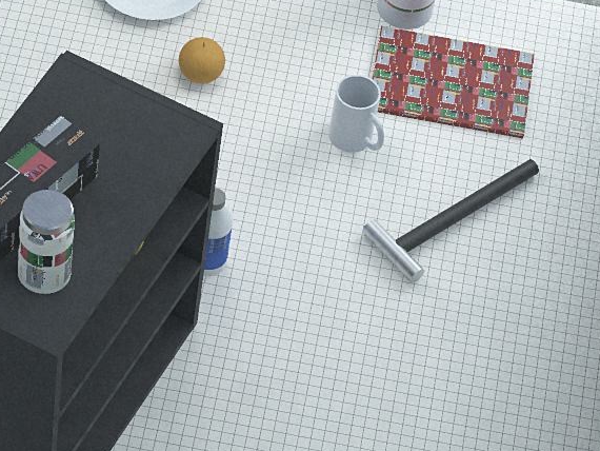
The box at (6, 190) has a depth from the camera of 3.55 m.
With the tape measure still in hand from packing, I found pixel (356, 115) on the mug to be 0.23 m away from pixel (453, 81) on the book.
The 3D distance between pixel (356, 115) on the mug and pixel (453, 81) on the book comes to 0.23 m.
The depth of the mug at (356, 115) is 4.26 m.
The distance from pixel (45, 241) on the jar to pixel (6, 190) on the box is 0.13 m.
